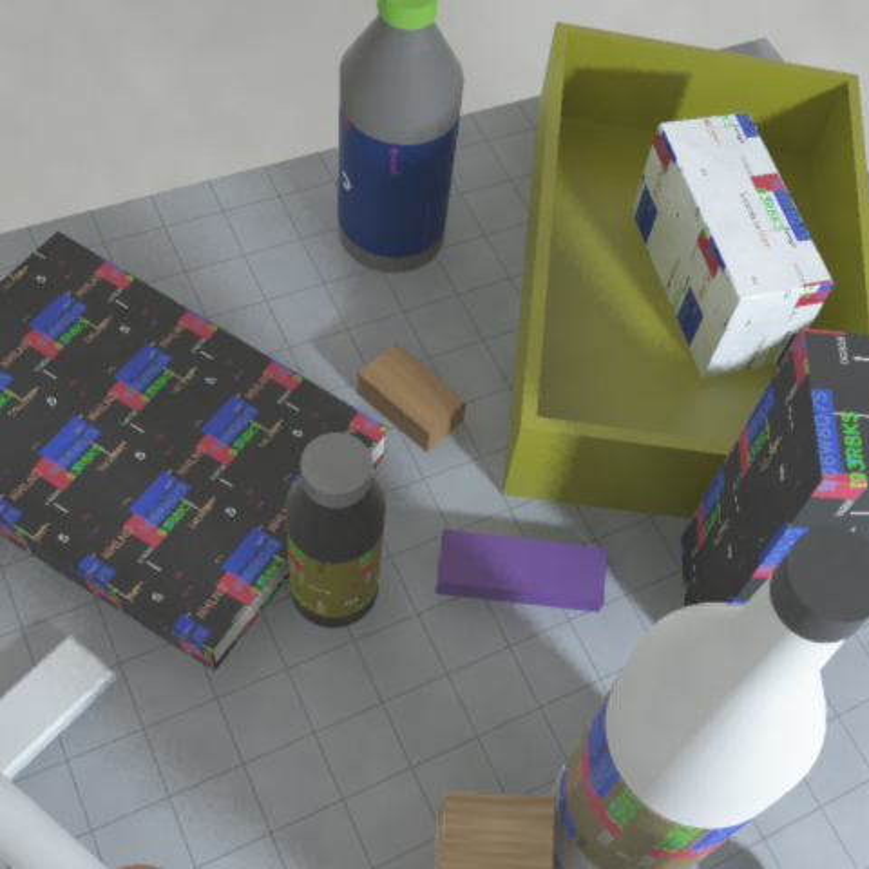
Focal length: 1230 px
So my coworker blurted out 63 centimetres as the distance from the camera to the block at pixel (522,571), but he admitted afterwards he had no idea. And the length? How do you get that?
Depth ≈ 64.7 cm
Edges: (438, 561), (604, 580)
Apparent span = sqrt((604 - 438)^2 + (580 - 561)^2) = 167 px
Real span = depth * apparent span / focal length = 64.7 * 167 / 1230 = 8.8 cm
